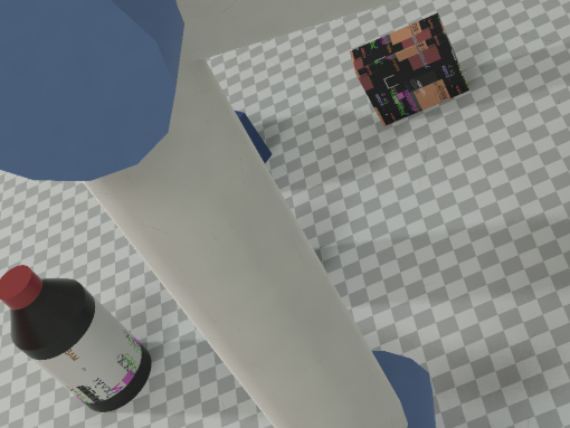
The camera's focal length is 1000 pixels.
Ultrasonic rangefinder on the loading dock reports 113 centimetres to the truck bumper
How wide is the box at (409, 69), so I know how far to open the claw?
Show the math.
Depth ~ 82.6 cm
Edges: (364, 89), (453, 51)
Size in pixels = sqrt((453 - 364)**2 + (89 - 51)**2) = 97 px
Actual size = depth * size in pixels / focal length = 82.6 * 97 / 1000 = 8.0 cm
